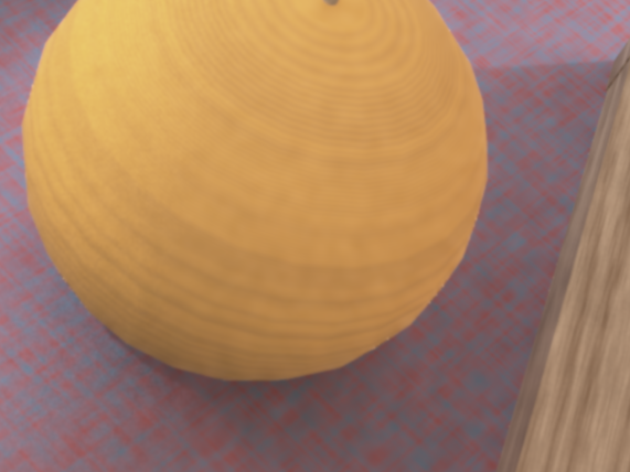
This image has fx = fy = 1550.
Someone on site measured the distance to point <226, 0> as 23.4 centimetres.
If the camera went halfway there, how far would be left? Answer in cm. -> It works out to 11.7 cm.
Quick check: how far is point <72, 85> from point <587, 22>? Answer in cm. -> A string stretched from point <72, 85> to point <587, 22> would measure 18.3 cm.
